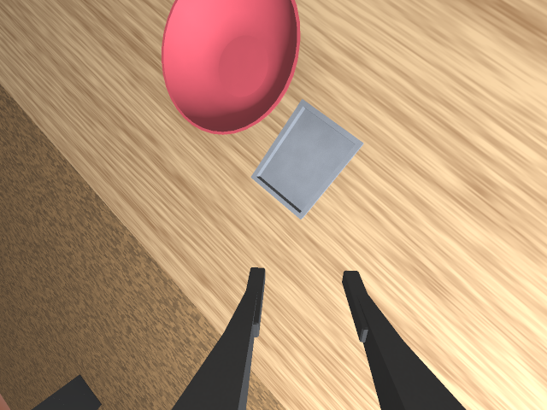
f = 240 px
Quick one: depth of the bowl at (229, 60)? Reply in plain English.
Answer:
The camera is 0.278 m from the bowl at (229, 60).
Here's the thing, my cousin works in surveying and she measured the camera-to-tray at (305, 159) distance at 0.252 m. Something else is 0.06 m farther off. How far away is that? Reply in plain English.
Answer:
That comes to 0.312 m.
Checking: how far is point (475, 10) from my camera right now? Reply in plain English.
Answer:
The camera is 0.187 m from point (475, 10).
